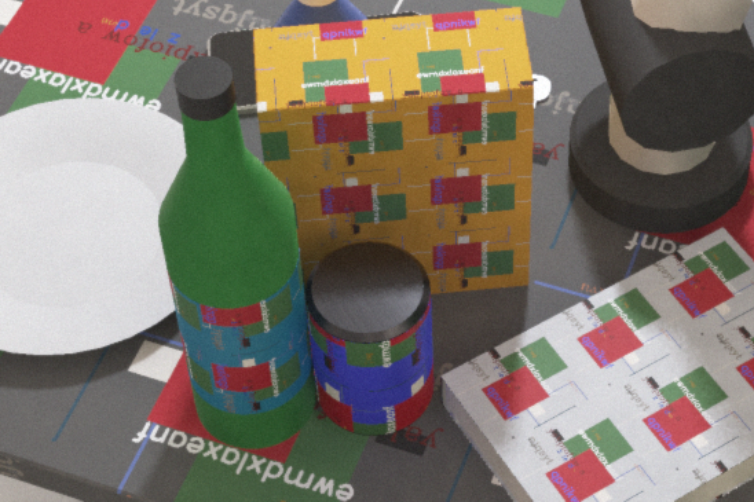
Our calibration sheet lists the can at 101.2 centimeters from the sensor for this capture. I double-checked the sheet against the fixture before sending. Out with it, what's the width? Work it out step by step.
Distance ≈ 101.2 cm (your figure)
Edges: (310, 341), (431, 335)
Span in pixels = sqrt((431 - 310)^2 + (341 - 335)^2) = 121 px
Focal length ≈ 1960 px
Physical span = distance * span in pixels / focal length = 101.2 * 121 / 1960 = 6.2 cm
